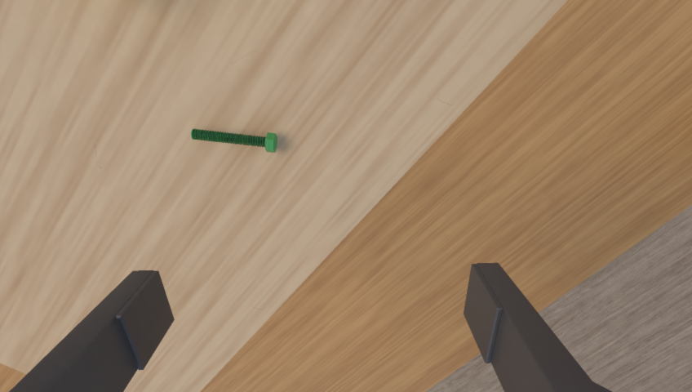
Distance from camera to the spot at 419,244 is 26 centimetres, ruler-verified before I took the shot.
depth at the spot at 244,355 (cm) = 30
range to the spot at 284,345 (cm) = 30
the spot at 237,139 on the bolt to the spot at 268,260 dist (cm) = 10
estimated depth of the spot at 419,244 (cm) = 26
